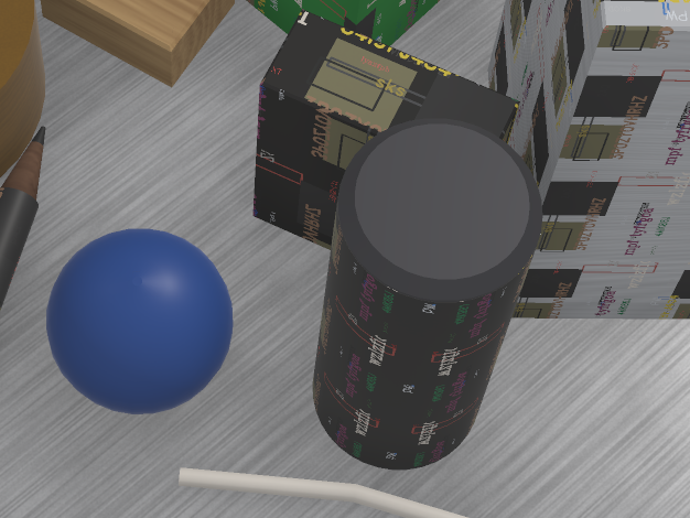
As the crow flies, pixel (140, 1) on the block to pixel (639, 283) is 18.9 centimetres.
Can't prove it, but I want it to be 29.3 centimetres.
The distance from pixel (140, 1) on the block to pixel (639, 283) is 18.9 centimetres.
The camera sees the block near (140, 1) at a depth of 64.5 centimetres.
